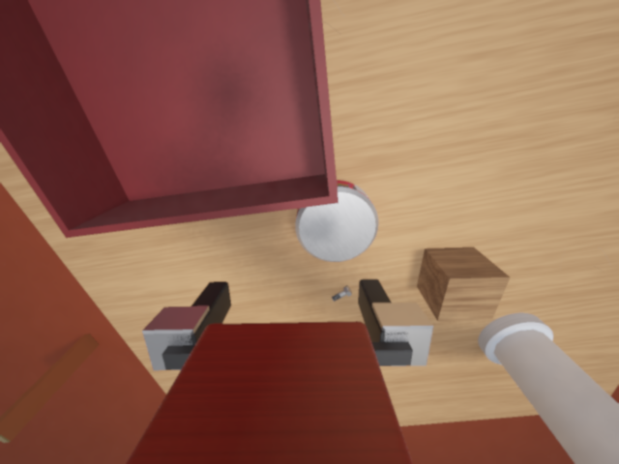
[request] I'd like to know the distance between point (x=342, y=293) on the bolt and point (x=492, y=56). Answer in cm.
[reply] 27.8 centimetres
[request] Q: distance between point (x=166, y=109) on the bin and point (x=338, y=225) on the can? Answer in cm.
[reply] 19.5 centimetres
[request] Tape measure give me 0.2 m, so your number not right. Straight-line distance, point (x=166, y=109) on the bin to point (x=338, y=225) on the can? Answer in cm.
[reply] 20 centimetres
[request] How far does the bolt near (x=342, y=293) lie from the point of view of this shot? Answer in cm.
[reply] 31.7 centimetres
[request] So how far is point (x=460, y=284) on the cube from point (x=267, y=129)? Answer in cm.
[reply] 25.2 centimetres
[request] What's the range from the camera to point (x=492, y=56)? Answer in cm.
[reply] 20.7 centimetres
